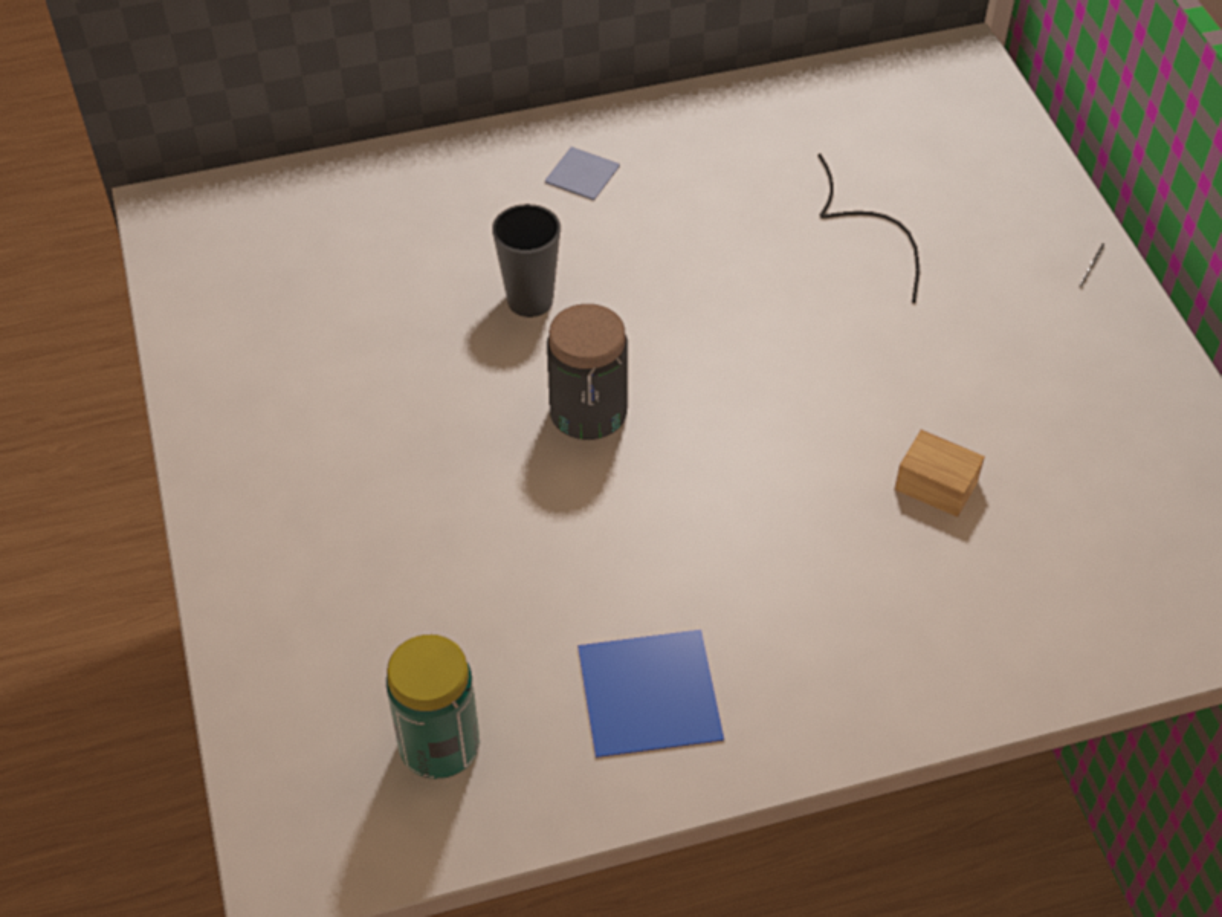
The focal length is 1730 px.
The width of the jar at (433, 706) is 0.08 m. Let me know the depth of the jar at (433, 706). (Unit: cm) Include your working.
Real size = 8.0 cm (as stated)
Edges: (391, 713), (474, 699)
Apparent size = sqrt((474 - 391)^2 + (713 - 699)^2) = 84 px
Depth = focal length * real size / apparent size = 1730 * 8.0 / 84 = 164.8 cm
